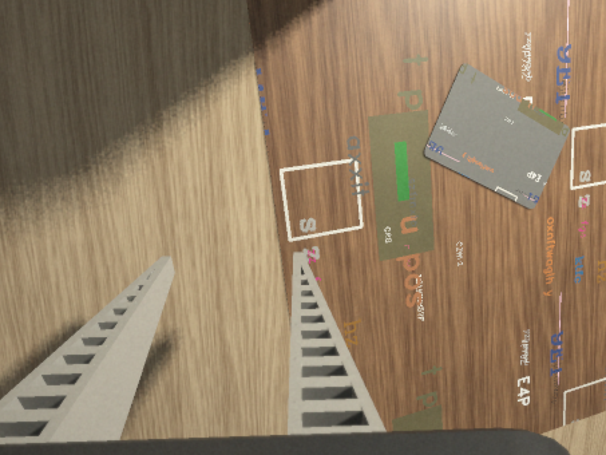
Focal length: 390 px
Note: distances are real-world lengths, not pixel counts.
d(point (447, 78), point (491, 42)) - 3.3 centimetres.
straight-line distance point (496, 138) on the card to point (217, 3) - 16.5 centimetres.
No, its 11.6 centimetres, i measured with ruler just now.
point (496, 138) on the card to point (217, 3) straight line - 11.6 centimetres.
